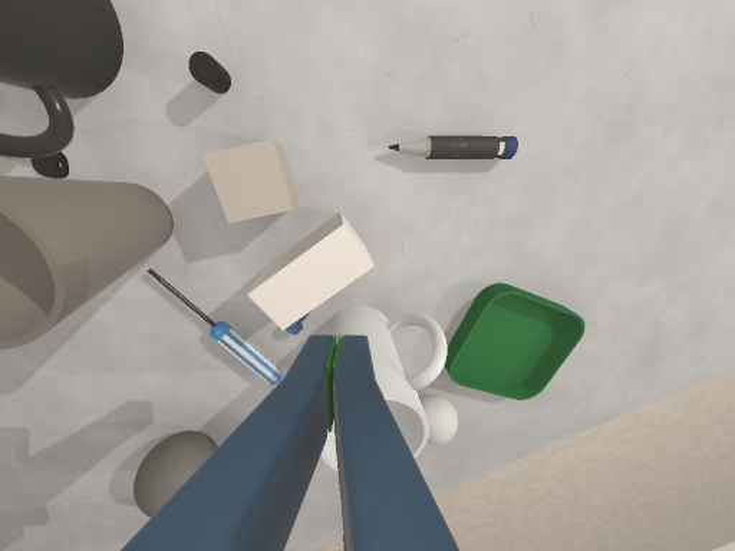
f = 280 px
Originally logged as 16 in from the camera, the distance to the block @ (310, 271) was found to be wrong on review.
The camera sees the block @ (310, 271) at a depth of 7.4 in.
